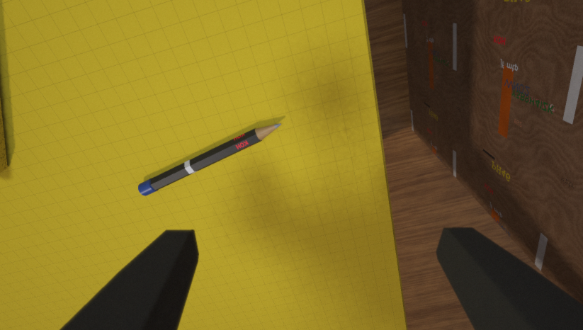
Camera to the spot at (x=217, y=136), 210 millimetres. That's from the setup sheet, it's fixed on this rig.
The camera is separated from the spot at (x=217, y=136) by 210 millimetres.
